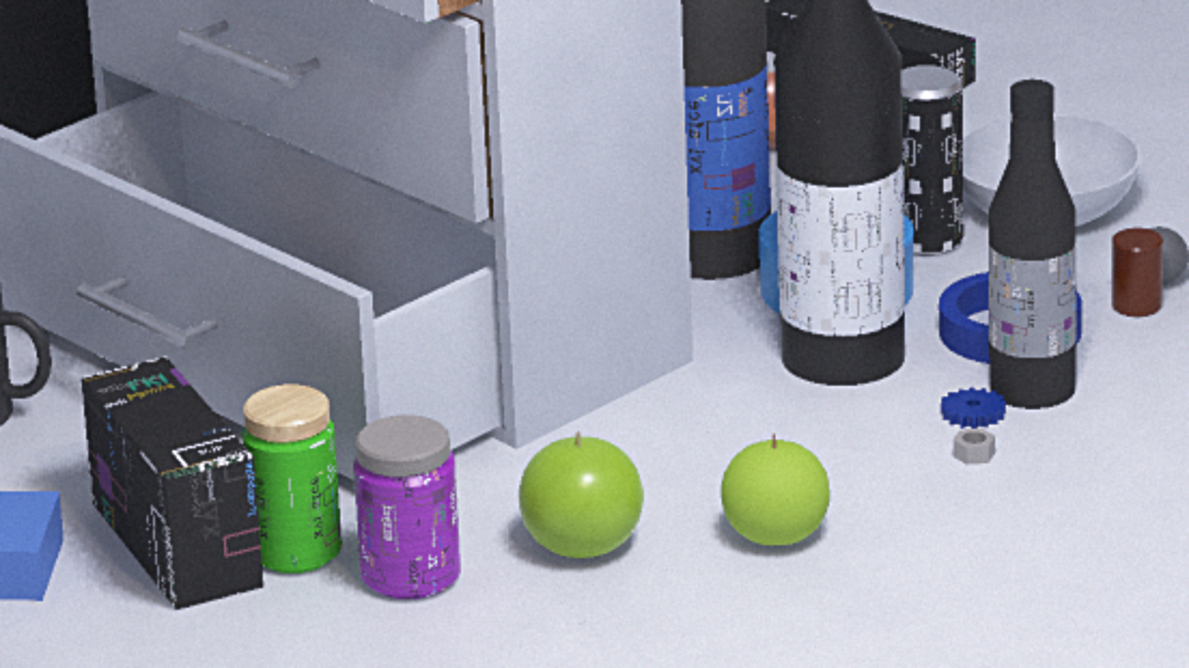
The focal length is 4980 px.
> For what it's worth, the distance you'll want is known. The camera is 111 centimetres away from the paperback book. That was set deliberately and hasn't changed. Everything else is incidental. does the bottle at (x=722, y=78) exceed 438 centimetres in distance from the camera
Nope
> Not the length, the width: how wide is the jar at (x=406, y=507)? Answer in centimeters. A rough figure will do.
6 centimetres
